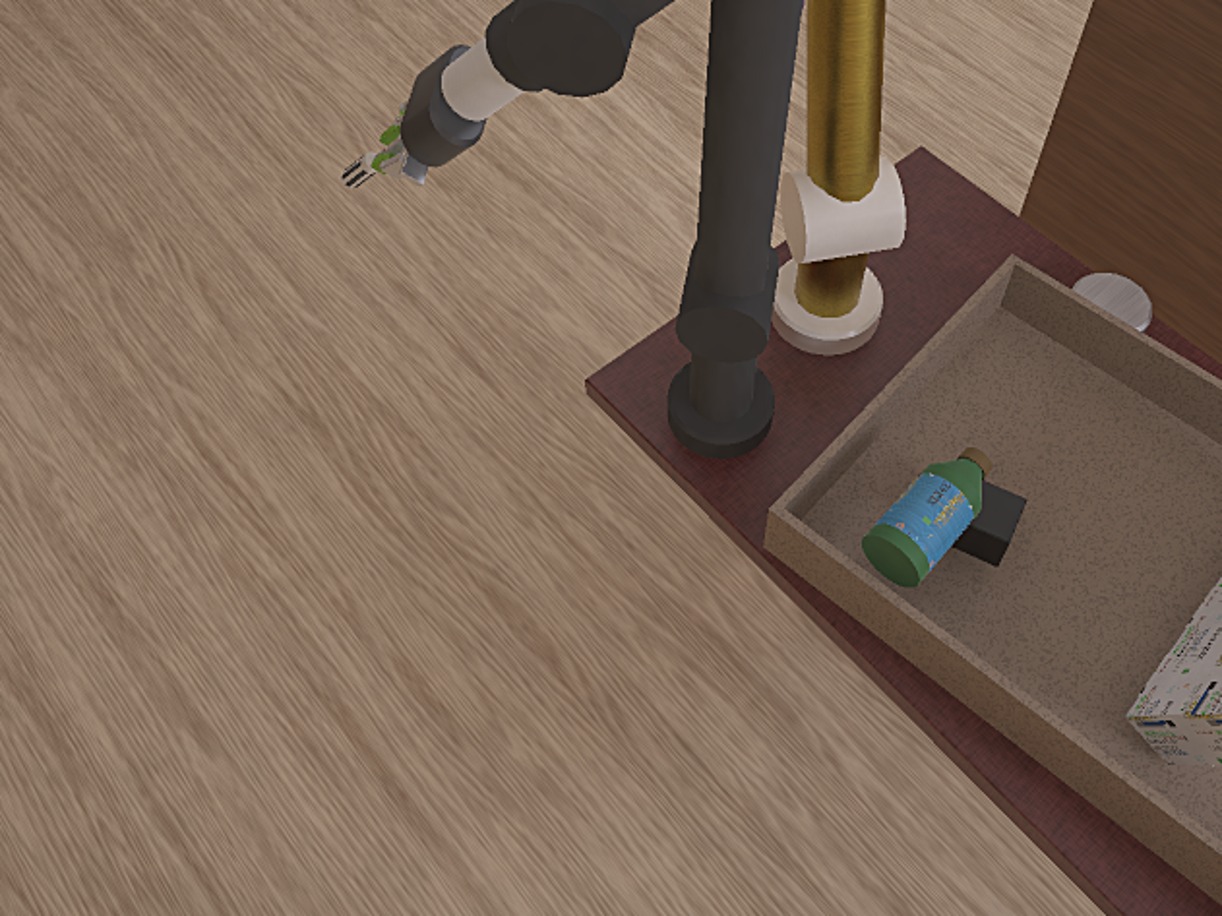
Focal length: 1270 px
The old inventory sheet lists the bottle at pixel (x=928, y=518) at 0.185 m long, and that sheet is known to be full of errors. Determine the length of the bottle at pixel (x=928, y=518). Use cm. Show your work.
Depth ≈ 112.6 cm
Opposite edges: (880, 573), (982, 454)
Size in the image = √((982 - 880)² + (573 - 454)²) = 157 px
Actual size = depth × size in the image / focal length = 112.6 × 157 / 1270 = 13.9 cm
